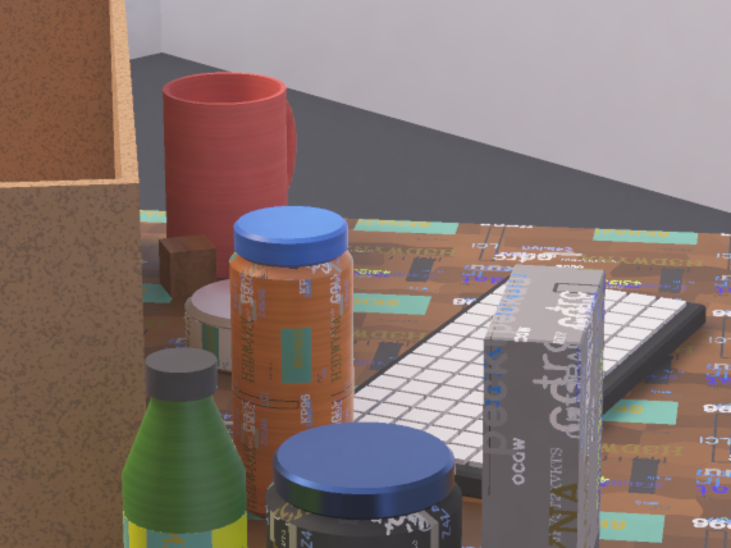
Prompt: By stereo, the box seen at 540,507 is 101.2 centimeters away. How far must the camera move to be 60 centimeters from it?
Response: 41.2 centimeters

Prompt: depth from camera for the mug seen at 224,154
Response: about 154.6 centimeters

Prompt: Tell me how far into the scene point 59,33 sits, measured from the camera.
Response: about 159 centimeters

